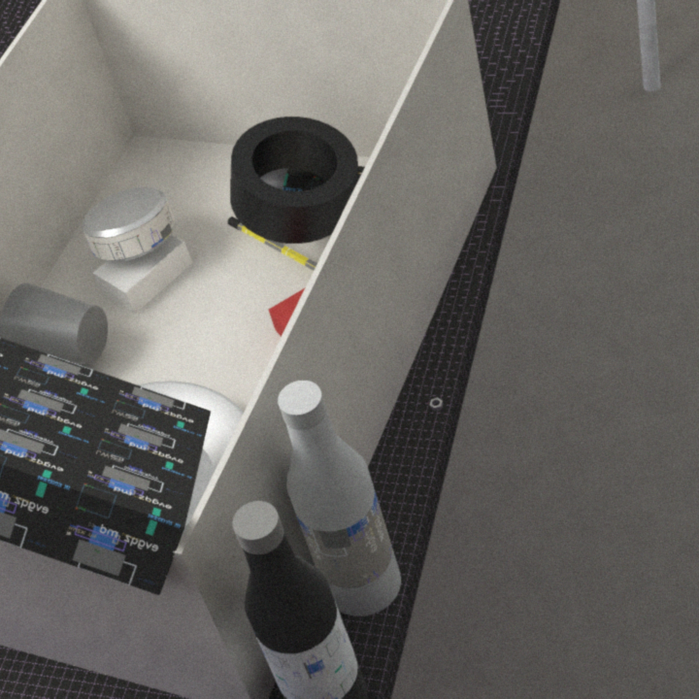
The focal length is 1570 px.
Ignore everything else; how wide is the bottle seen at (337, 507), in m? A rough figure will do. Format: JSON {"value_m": 0.06}
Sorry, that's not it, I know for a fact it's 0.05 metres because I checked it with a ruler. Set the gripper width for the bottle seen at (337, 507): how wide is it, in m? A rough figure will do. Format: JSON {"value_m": 0.05}
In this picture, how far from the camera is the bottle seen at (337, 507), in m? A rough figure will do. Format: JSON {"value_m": 0.96}
